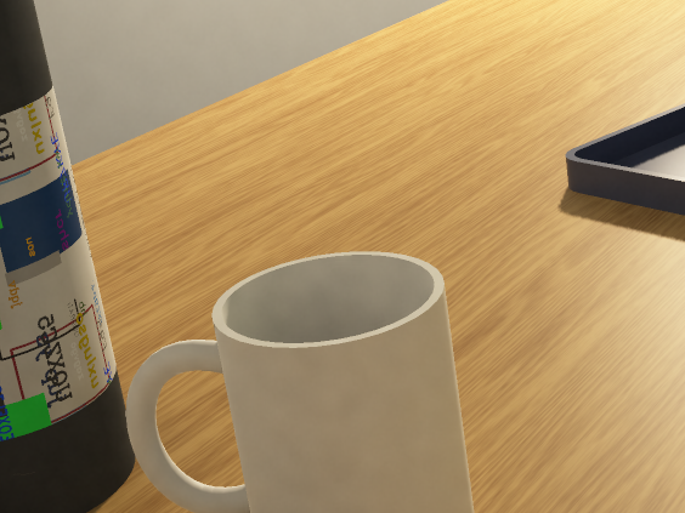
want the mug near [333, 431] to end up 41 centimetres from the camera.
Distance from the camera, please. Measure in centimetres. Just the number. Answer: 36.3
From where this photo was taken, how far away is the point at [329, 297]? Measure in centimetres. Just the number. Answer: 42.4
